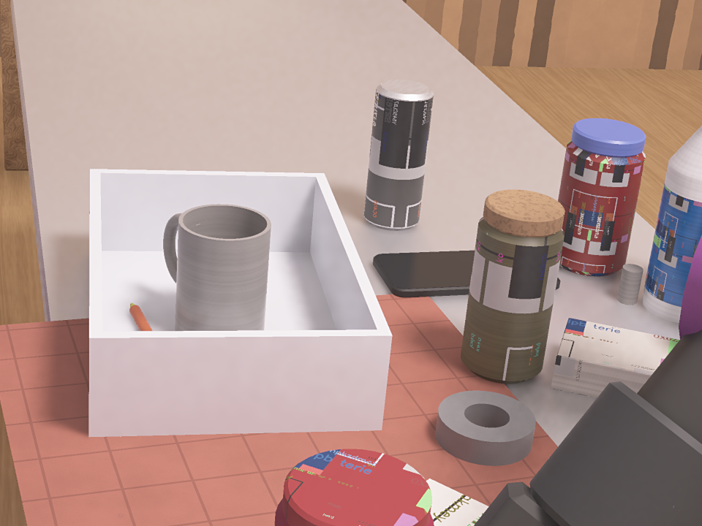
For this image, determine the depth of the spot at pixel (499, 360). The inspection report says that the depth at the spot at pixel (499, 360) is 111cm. 111cm
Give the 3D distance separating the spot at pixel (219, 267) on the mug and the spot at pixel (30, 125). around 59.6cm
